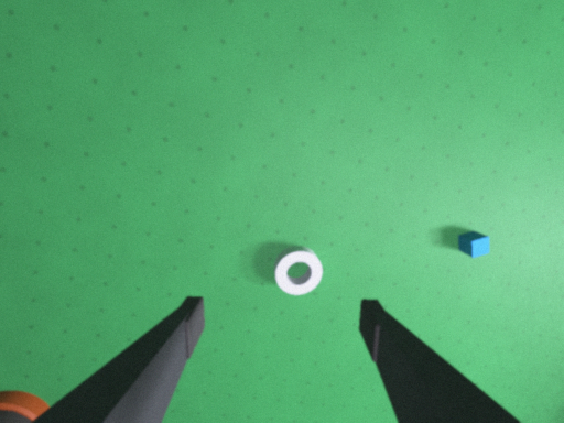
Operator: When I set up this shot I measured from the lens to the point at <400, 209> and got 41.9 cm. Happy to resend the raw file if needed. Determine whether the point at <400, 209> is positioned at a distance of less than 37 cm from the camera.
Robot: No.
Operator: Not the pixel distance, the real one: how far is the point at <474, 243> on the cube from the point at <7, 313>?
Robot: 69.8 cm.
